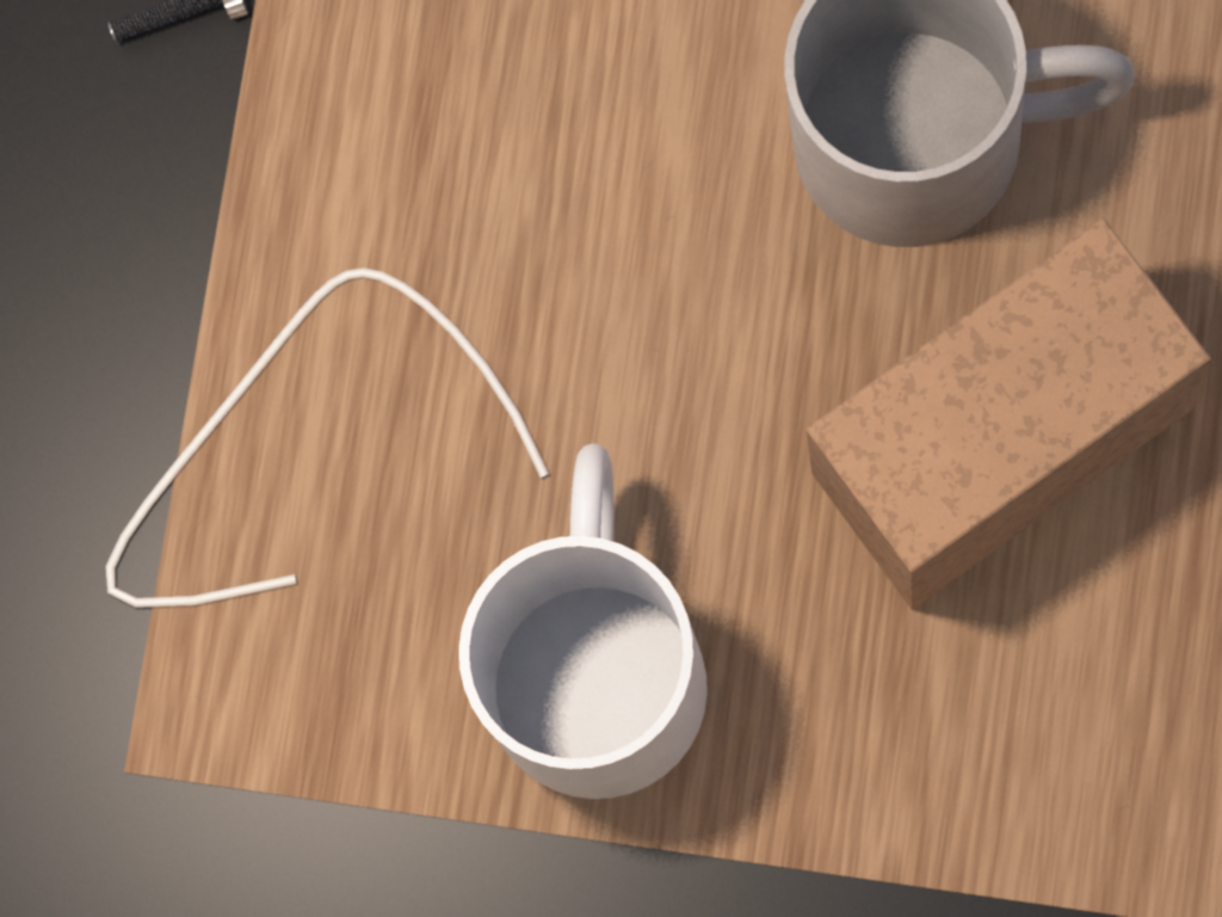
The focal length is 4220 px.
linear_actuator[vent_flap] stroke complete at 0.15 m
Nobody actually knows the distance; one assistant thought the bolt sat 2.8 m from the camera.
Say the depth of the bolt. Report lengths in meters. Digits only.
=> 1.45
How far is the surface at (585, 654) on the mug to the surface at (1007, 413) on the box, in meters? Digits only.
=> 0.17
